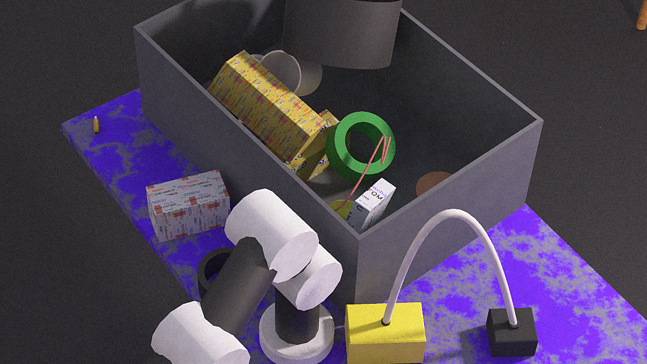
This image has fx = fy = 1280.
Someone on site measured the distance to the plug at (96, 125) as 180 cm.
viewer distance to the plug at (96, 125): 180 cm
